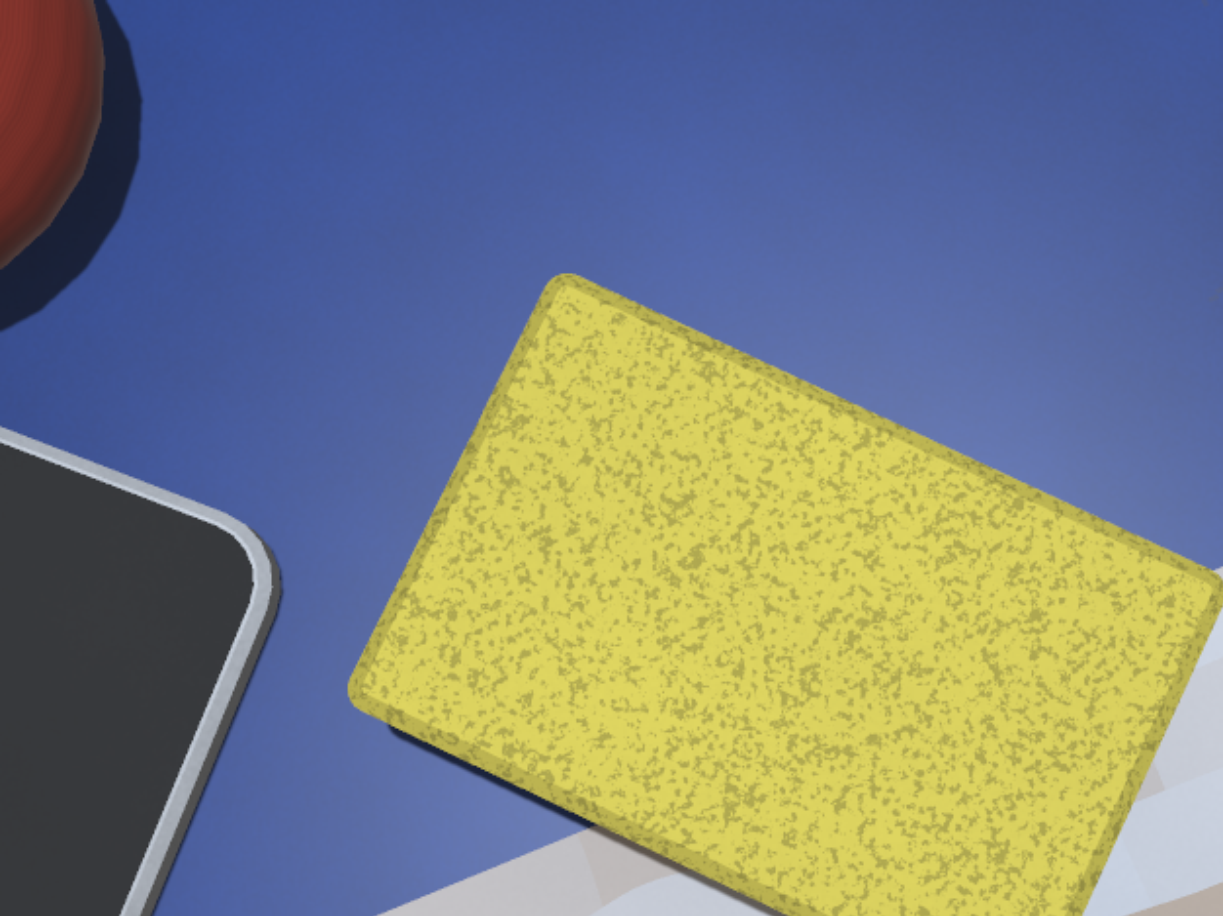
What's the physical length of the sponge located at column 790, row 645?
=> about 8.6 cm
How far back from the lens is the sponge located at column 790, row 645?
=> about 25.7 cm
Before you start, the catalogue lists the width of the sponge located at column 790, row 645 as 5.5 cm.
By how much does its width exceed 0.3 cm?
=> 5.2 cm
